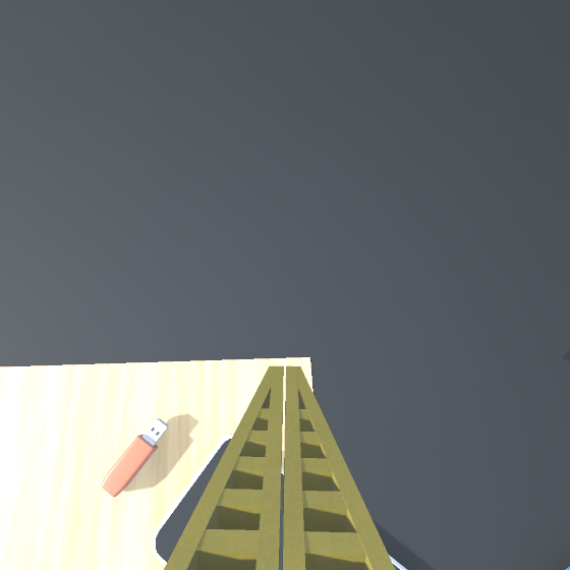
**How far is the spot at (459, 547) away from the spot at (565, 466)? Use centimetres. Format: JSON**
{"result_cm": 9}

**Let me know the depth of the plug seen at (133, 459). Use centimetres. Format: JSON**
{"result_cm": 19}

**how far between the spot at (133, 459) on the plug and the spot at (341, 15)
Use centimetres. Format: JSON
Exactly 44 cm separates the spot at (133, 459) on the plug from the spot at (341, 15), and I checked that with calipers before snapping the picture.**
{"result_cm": 44}

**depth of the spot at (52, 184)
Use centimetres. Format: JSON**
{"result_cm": 25}

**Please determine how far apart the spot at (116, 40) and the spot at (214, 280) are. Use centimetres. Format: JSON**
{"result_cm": 24}

